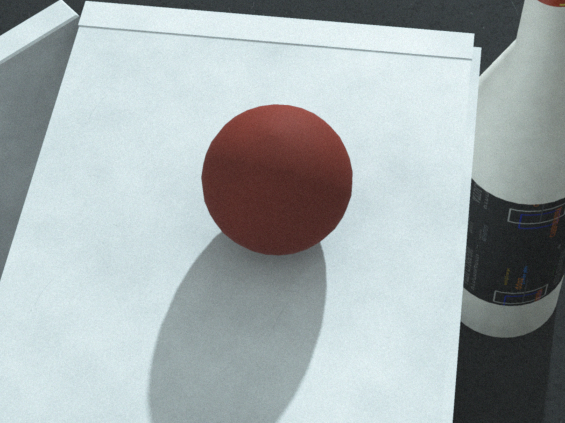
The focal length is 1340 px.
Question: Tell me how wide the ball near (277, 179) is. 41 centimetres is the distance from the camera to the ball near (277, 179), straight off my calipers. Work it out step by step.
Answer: Depth = 41.0 cm, as given
Edges: (203, 189), (352, 169)
Size in pixels = √((352 - 203)² + (189 - 169)²) = 150 px
Actual size = depth × size in pixels / focal length = 41.0 × 150 / 1340 = 4.6 cm
